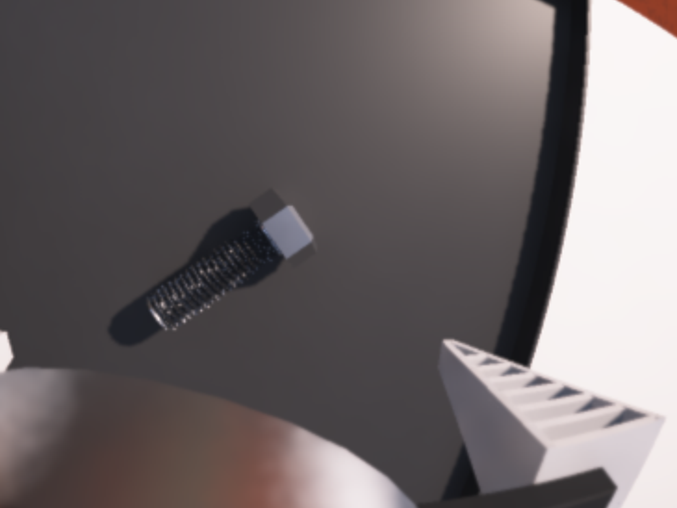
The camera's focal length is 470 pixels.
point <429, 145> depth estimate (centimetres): 19
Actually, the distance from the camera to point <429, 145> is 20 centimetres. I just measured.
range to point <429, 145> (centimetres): 20
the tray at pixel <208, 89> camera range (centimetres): 17
